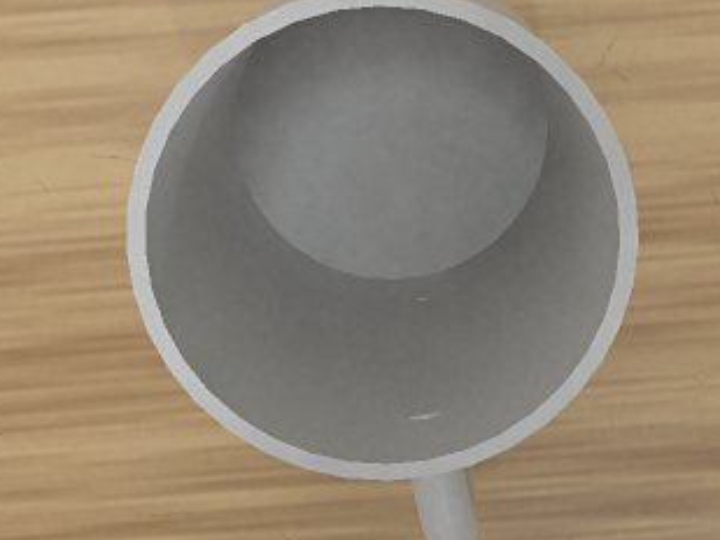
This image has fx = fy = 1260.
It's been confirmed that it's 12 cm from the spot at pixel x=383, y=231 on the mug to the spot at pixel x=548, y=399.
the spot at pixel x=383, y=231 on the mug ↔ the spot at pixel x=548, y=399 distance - 12 cm.
